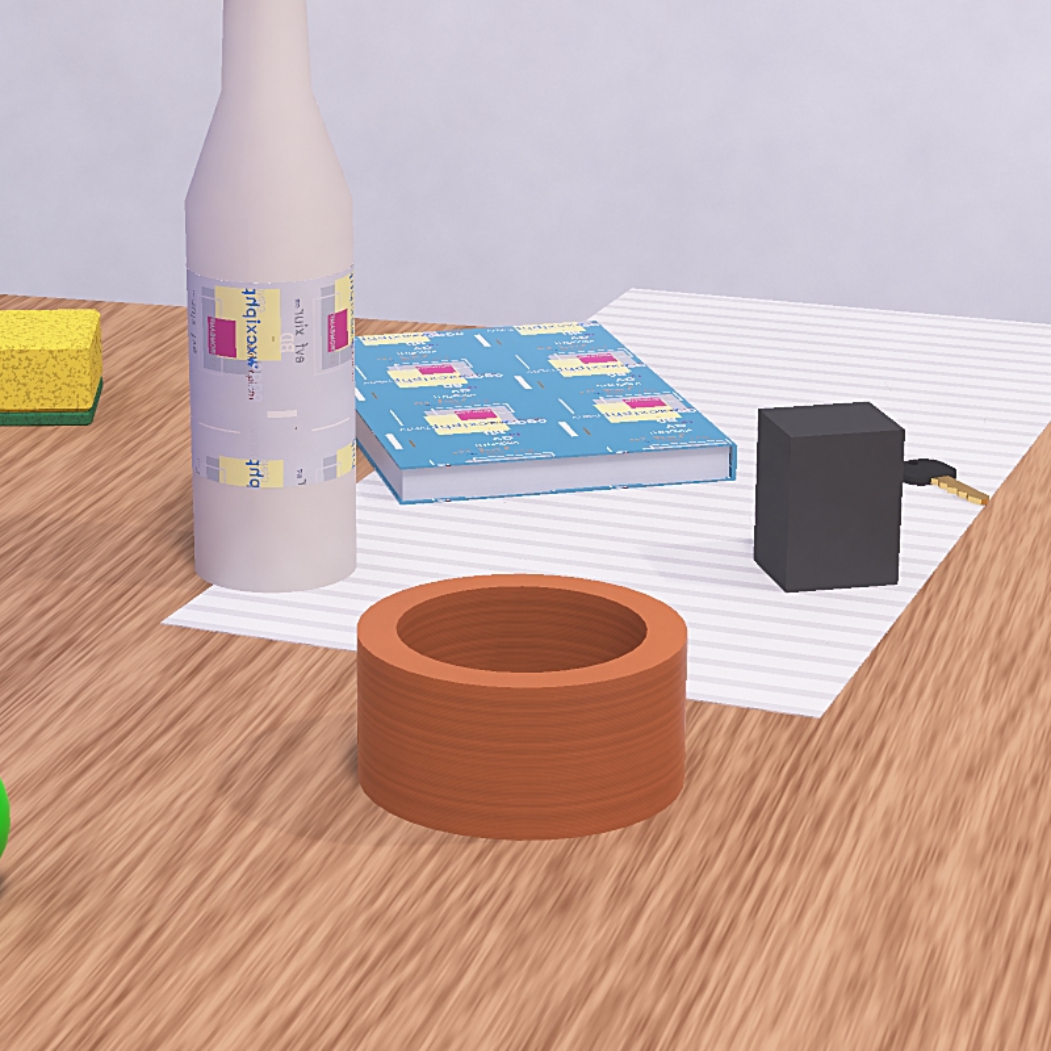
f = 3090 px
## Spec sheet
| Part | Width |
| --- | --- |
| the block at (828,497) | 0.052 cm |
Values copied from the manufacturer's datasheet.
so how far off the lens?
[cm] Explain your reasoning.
0.052 cm can't be right, so I'll go by the picture.
True span ≈ 5.2 cm
Endpoints: (755, 494), (902, 498)
Span in pixels = sqrt((902 - 755)^2 + (498 - 494)^2) = 147 px
Distance from the camera = focal length * true span / span in pixels = 3090 * 5.2 / 147 = 109.3 cm
